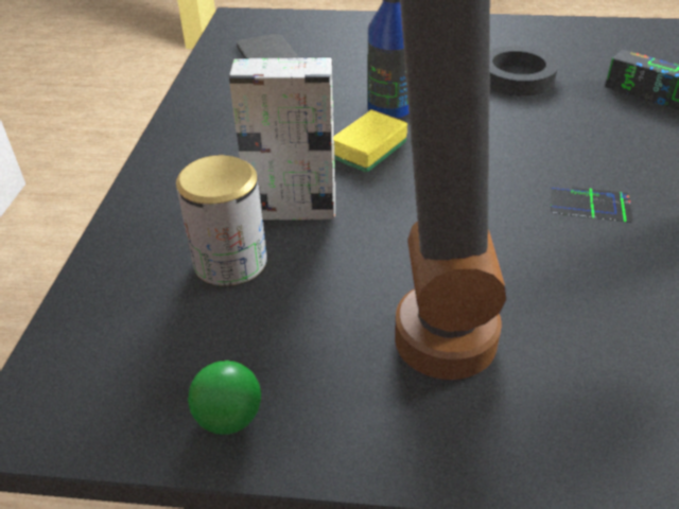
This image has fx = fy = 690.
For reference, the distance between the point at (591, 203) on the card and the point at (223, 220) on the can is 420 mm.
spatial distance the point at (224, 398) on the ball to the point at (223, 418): 16 mm
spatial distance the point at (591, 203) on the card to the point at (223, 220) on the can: 420 mm
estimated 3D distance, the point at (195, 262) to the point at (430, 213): 275 mm
